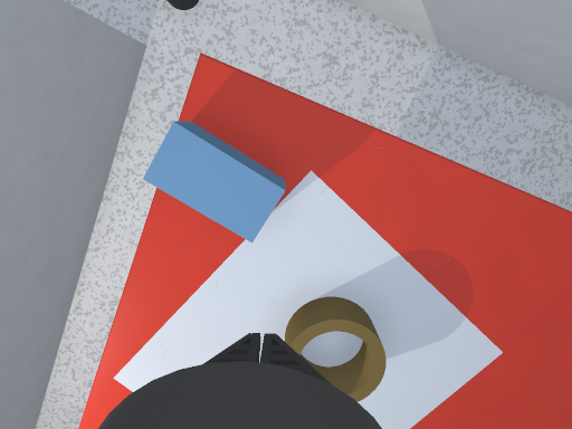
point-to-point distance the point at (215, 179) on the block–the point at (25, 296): 0.715 m.
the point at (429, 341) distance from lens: 0.421 m.
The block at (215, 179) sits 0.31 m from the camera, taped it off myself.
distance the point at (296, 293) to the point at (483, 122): 0.797 m.
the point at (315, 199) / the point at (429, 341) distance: 0.21 m.
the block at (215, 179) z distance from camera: 0.31 m.
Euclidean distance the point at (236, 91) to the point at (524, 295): 0.373 m.
